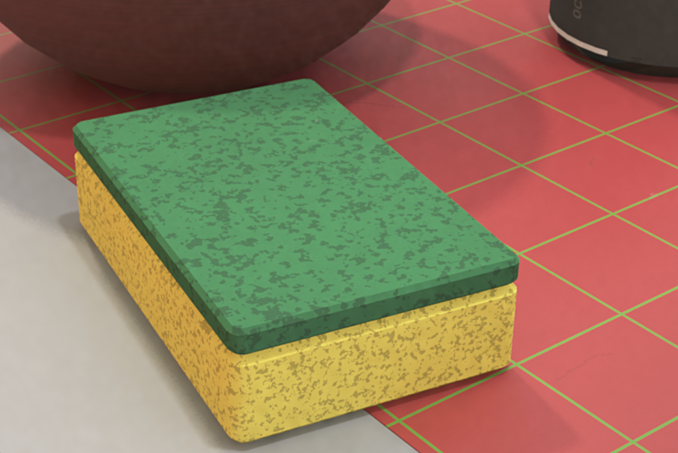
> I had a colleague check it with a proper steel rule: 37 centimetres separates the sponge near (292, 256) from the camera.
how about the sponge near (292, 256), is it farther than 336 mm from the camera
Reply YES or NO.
YES
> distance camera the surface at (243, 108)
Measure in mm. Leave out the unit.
445
